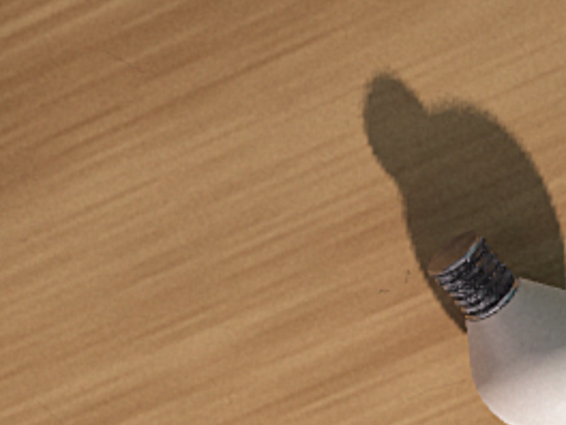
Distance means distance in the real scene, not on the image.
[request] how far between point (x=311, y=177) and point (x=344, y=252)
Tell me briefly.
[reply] About 19 millimeters, straight-line.
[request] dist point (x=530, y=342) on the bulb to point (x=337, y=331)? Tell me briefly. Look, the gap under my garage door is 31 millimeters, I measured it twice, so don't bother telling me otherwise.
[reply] Approximately 46 millimeters.
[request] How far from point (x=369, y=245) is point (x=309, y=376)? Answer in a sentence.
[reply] The distance is about 34 millimeters.
